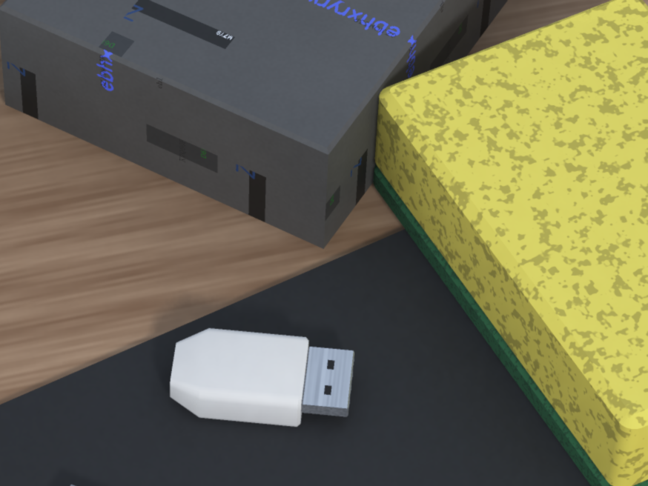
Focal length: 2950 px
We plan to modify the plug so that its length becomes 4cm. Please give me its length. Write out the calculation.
Distance ~ 56.6 cm
Edges: (172, 369), (350, 386)
Span in the image = sqrt((350 - 172)**2 + (386 - 369)**2) = 179 px
Actual span = distance * span in the image / focal length = 56.6 * 179 / 2950 = 3.4 cm
